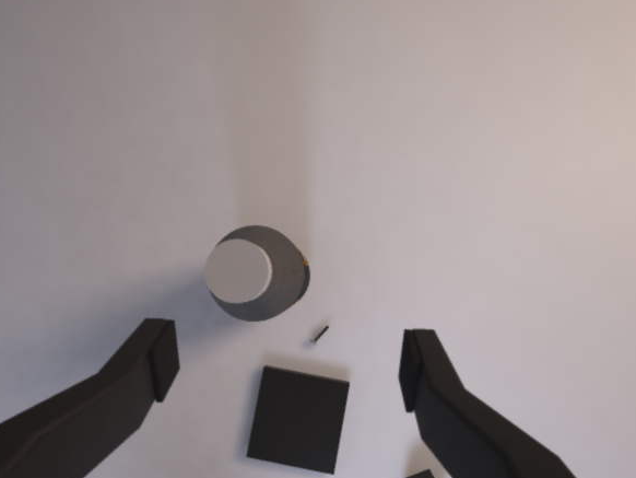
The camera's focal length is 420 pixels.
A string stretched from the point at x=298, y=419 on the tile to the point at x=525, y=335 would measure 7.9 inches.
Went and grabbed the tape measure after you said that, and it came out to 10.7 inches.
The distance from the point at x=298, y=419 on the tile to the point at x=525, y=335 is 10.7 inches.
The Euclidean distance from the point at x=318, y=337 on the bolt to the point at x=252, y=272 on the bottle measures 9 inches.
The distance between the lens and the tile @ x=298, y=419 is 18.1 inches.
